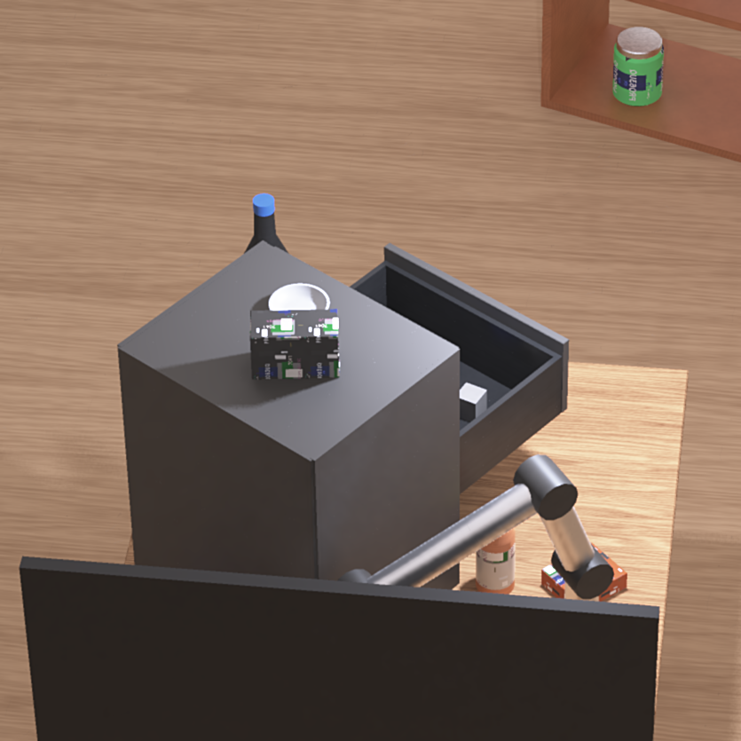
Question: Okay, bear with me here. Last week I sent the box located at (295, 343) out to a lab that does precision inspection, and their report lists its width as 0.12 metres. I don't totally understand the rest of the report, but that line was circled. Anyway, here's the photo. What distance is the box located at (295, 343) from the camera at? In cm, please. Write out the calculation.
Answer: Physical size = 12.0 cm (from the question)
Opposite edges: (250, 345), (338, 343)
Size in the image = sqrt((338 - 250)^2 + (345 - 343)^2) = 88 px
Focal length ≈ 3840 px
Distance from the camera = focal length * physical size / size in the image = 3840 * 12.0 / 88 = 523.6 cm
